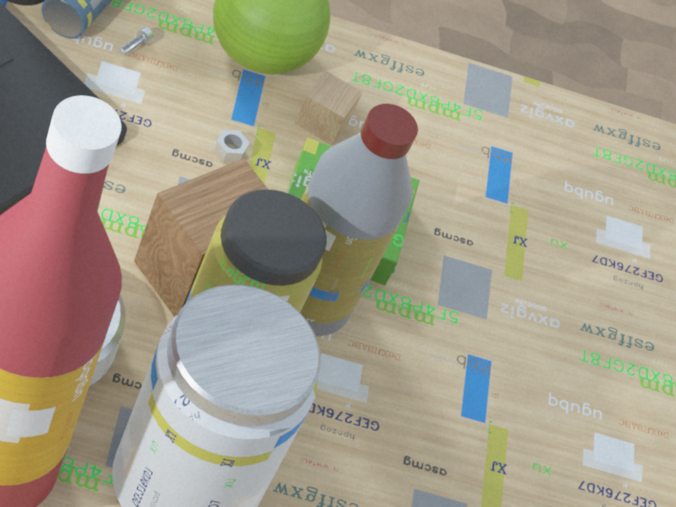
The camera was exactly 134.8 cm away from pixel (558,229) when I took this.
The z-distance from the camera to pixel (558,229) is 134.8 cm.
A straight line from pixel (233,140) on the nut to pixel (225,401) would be 36.1 cm long.
